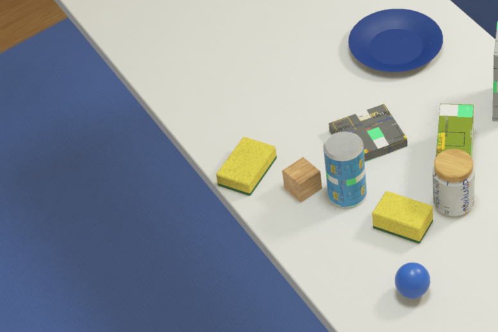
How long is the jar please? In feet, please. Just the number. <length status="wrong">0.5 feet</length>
0.4
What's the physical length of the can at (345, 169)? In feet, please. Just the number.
0.4
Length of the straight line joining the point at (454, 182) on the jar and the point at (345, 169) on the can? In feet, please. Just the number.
0.6
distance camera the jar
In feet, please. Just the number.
7.6
